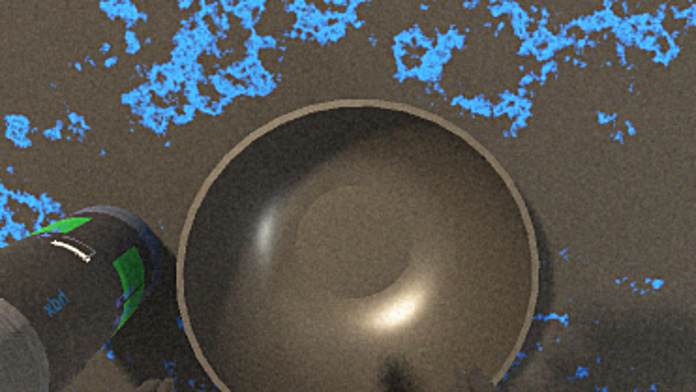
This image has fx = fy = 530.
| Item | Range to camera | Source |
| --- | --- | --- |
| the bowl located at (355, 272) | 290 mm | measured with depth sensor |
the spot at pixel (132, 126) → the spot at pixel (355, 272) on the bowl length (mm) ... 140
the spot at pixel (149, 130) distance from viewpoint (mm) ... 276
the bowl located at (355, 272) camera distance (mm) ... 290
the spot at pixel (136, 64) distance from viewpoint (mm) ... 268
